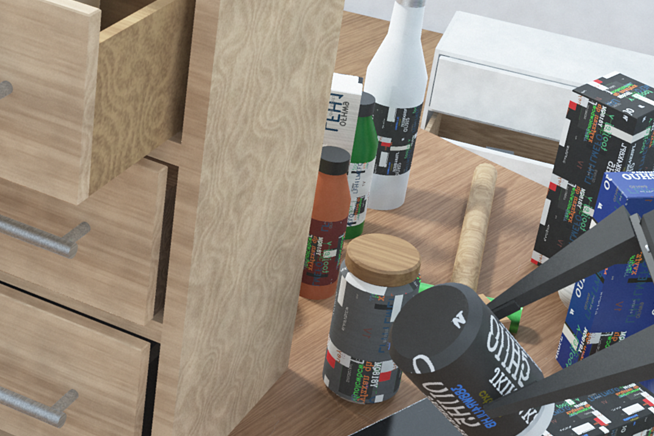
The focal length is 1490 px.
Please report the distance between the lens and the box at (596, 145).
That's 136.6 centimeters.

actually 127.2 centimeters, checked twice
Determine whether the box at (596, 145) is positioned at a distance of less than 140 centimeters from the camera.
Yes.

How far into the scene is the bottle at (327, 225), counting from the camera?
The camera is 121.7 centimeters from the bottle at (327, 225).

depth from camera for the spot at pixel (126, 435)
That's 97.7 centimeters.

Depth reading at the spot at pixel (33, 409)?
The depth is 95.8 centimeters.

